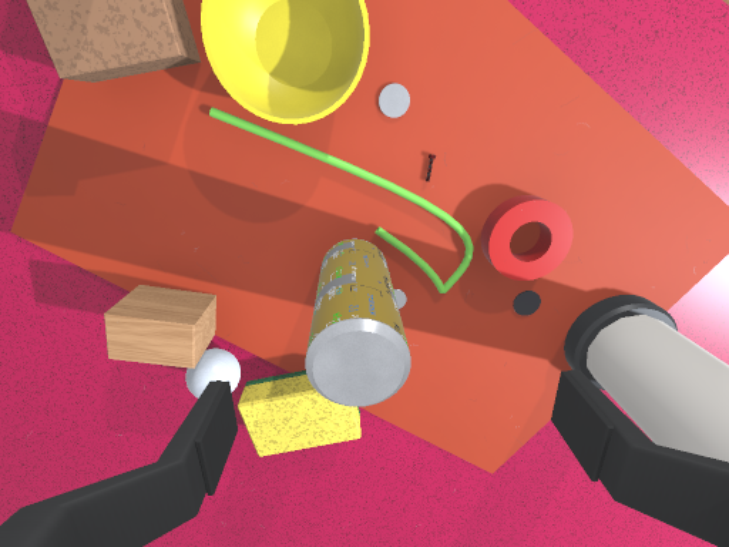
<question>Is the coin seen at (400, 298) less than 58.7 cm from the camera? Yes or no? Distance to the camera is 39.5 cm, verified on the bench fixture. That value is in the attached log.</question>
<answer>yes</answer>
